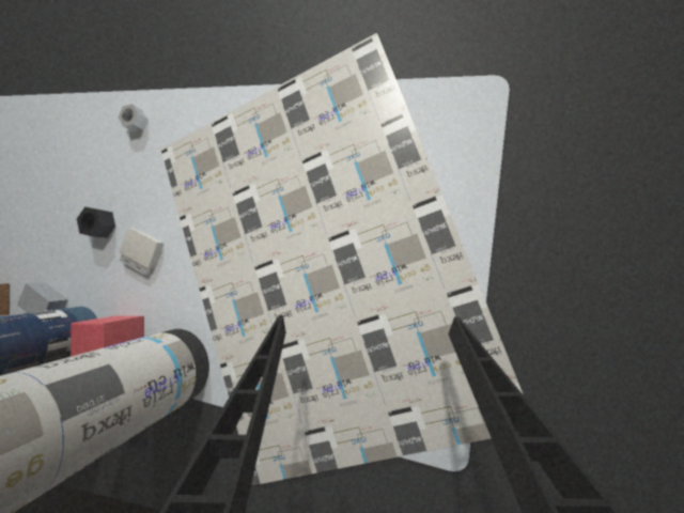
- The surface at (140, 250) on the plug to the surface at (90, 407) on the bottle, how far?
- Straight line: 0.134 m.
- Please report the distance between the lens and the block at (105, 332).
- The camera is 0.2 m from the block at (105, 332).
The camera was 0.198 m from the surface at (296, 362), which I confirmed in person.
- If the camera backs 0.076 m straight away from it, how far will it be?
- That comes to 0.274 m.
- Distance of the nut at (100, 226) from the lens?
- 0.232 m from the camera.
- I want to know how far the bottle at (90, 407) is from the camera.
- That's 0.134 m.
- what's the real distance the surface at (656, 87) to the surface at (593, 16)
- It comes to 0.06 m.
